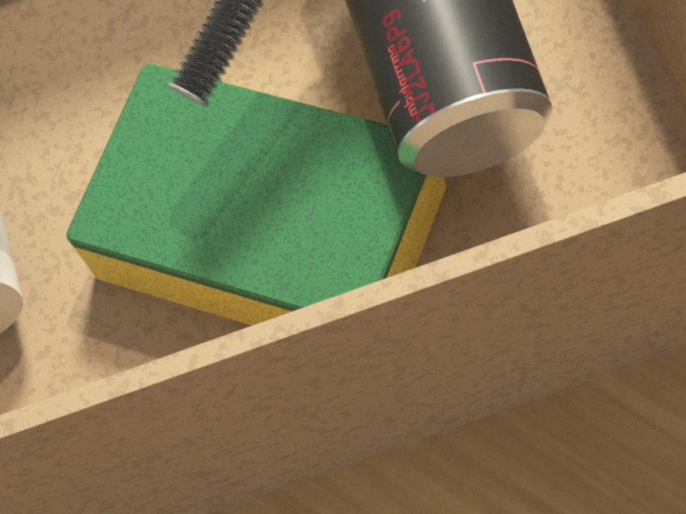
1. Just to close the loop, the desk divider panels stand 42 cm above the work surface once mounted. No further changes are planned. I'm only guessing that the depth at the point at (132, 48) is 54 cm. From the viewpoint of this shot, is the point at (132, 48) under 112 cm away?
yes
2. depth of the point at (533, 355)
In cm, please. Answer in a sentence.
The depth is 58.7 cm.
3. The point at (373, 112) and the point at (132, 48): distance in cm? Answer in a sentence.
I get 10.1 cm.
